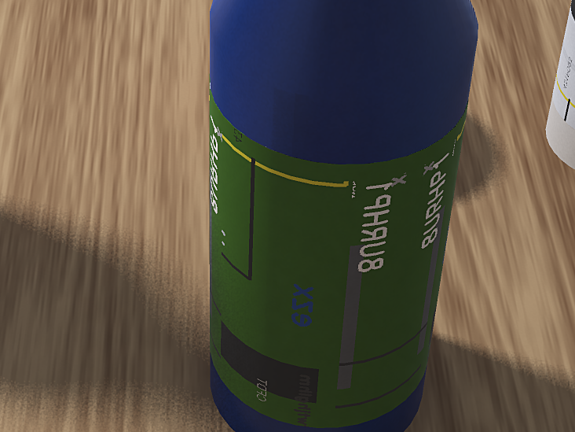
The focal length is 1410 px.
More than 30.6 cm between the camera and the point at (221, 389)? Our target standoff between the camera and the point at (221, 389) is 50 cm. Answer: yes
